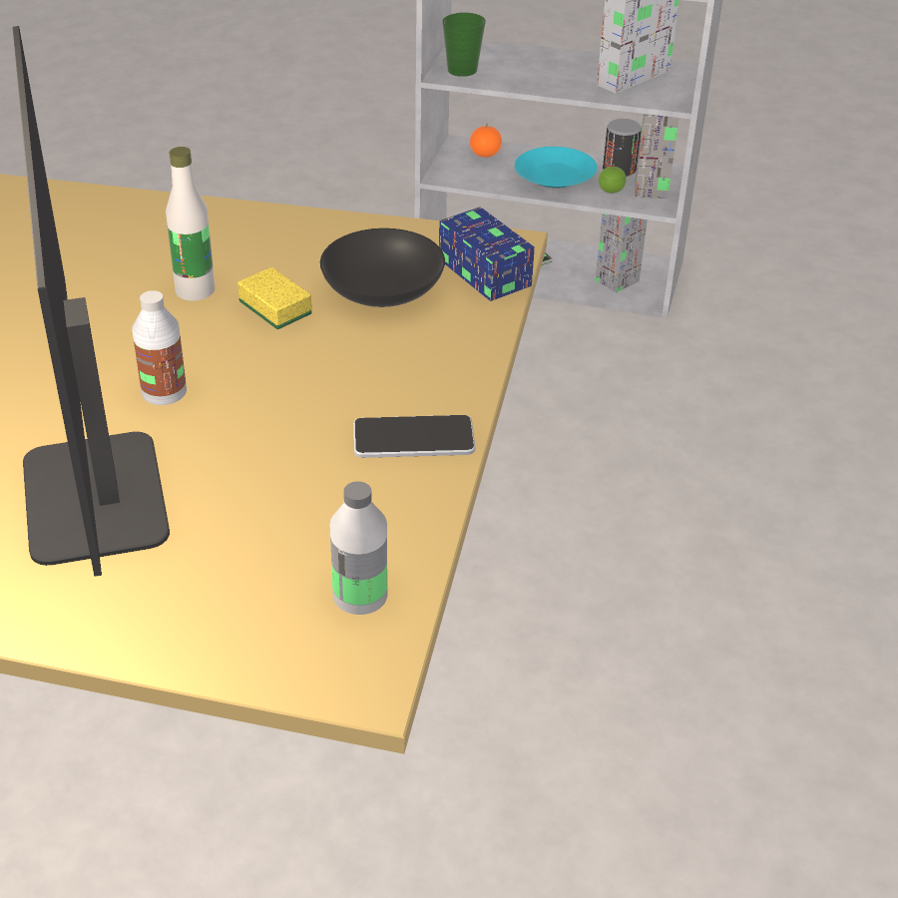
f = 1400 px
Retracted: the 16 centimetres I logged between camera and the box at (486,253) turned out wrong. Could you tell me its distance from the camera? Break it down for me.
Actual span ≈ 9.9 cm
Edges: (465, 280), (506, 225)
Apparent span = √((506 - 465)² + (280 - 225)²) = 69 px
Distance = focal length · actual span / apparent span = 1400 · 9.9 / 69 = 200.9 cm
